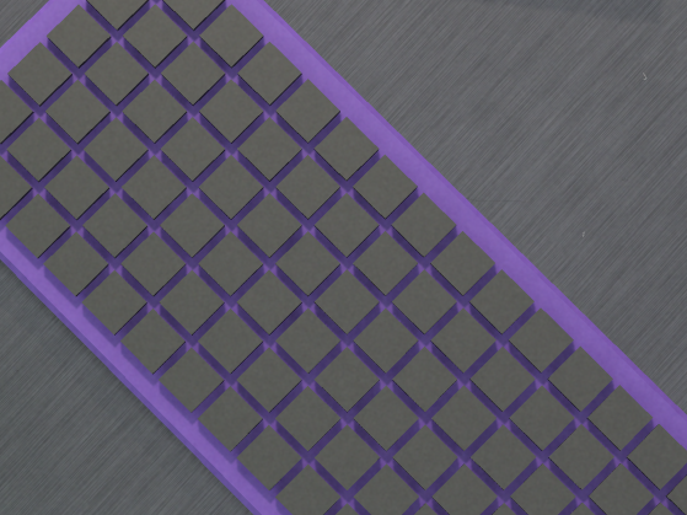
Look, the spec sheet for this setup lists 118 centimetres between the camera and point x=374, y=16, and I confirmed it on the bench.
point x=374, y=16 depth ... 118 centimetres.
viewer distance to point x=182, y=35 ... 116 centimetres.
